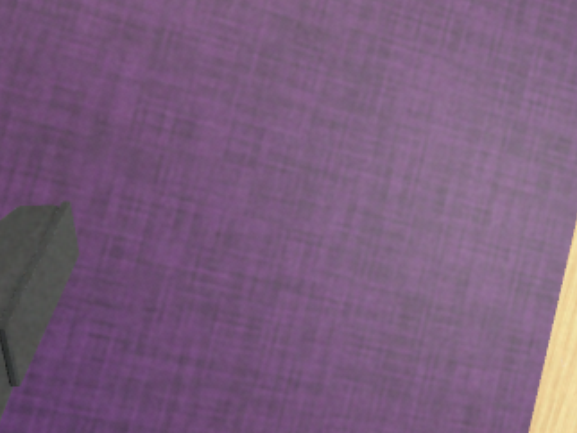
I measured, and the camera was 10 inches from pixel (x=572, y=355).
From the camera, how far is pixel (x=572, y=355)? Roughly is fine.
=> Relative to the camera, pixel (x=572, y=355) sits at a depth of 10 inches.
